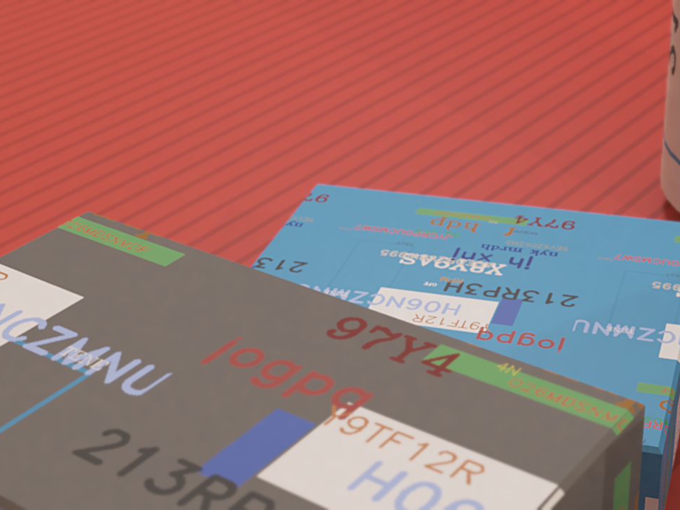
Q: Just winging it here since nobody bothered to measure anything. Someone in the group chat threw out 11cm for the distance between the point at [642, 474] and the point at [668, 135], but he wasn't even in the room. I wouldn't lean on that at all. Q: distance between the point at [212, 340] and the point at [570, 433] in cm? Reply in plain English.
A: I get 4.9cm.
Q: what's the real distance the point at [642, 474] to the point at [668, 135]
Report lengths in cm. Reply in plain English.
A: Around 13.2cm, point to point.
